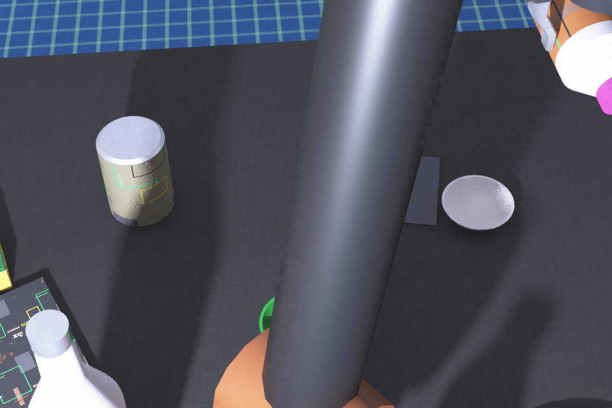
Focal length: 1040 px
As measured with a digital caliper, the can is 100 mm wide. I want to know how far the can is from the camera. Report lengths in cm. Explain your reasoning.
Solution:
Actual size = 10.0 cm (given)
Edges: (103, 176), (169, 165)
Apparent size = sqrt((169 - 103)^2 + (176 - 165)^2) = 67 px
Distance from the camera = focal length * actual size / apparent size = 1040 * 10.0 / 67 = 155.2 cm
